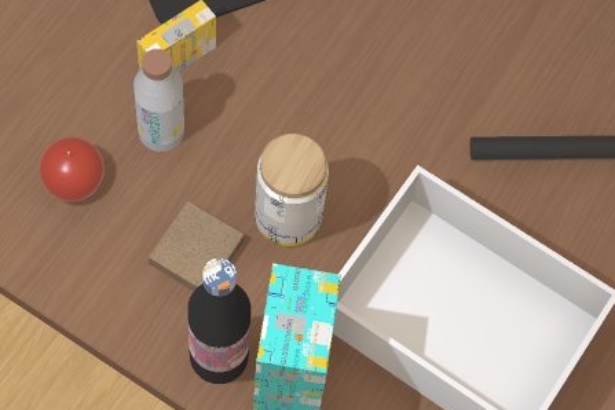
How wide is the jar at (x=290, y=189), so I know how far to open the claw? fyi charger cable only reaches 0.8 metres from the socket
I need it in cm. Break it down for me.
Depth ≈ 162.4 cm
Edge pixels: (256, 186), (326, 192)
Apparent size = √((326 − 256)² + (192 − 186)²) = 70 px
Focal length ≈ 1640 px
Real size = depth × apparent size ÷ focal length = 162.4 × 70 ÷ 1640 = 6.9 cm
